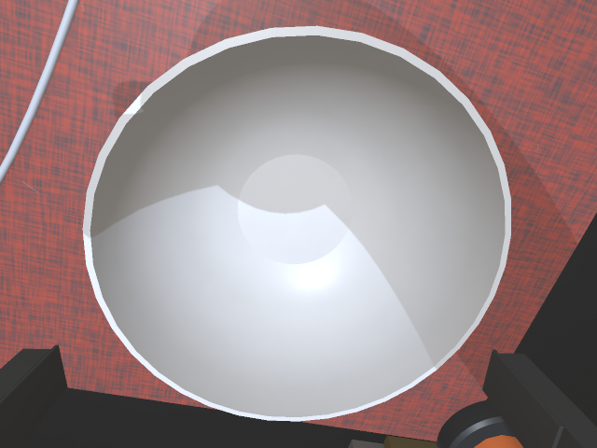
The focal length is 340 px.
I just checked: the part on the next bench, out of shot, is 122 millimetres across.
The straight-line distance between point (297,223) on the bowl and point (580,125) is 201 millimetres.
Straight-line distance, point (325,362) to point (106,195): 157 millimetres.
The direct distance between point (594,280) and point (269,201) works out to 1762 millimetres.
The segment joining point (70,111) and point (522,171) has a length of 296 millimetres.
